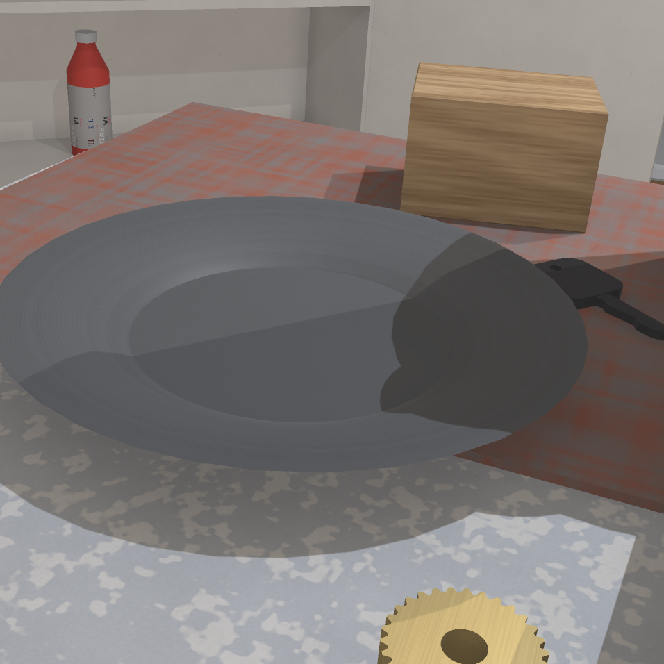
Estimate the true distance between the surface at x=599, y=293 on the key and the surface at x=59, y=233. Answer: Taking depth into account, the surface at x=599, y=293 on the key and the surface at x=59, y=233 are 17.4 cm apart.
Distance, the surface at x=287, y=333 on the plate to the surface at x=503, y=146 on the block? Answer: The 3D distance between the surface at x=287, y=333 on the plate and the surface at x=503, y=146 on the block comes to 12.4 cm.
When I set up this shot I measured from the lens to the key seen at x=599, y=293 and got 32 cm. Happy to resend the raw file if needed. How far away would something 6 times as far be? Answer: That would be 192 cm.
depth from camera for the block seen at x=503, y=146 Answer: The distance from the camera to the block seen at x=503, y=146 is 36.5 cm.
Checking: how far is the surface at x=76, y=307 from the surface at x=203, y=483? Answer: From the surface at x=76, y=307 to the surface at x=203, y=483 it is 7.3 cm.
